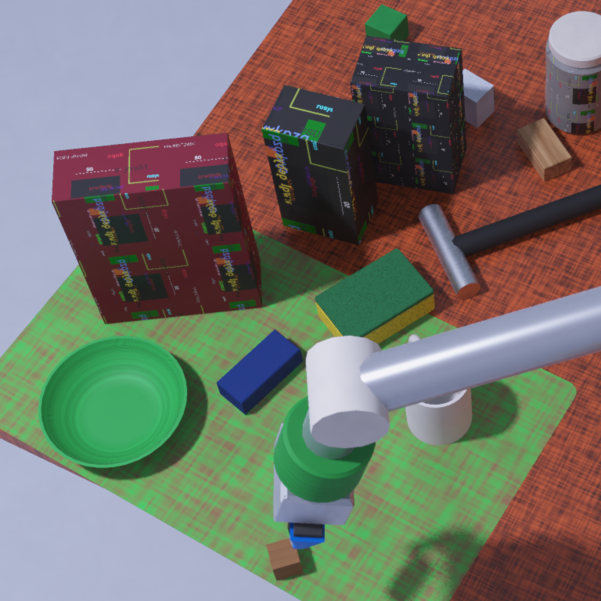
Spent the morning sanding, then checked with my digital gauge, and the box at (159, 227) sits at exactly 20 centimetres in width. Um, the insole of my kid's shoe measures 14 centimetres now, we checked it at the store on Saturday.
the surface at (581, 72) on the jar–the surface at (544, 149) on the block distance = 11 centimetres
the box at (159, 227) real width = 20 centimetres
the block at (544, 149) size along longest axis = 8 centimetres
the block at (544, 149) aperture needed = 4 centimetres
